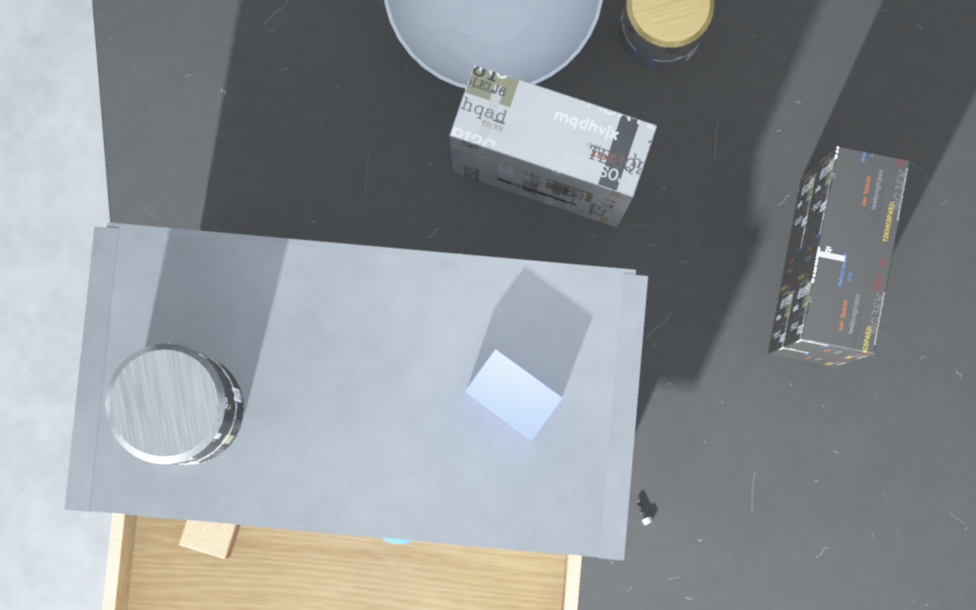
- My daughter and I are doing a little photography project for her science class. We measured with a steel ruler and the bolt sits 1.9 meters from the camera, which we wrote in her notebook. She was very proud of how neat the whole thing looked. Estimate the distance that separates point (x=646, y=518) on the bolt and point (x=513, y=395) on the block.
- 0.5 meters
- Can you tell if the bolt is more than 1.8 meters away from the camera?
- yes
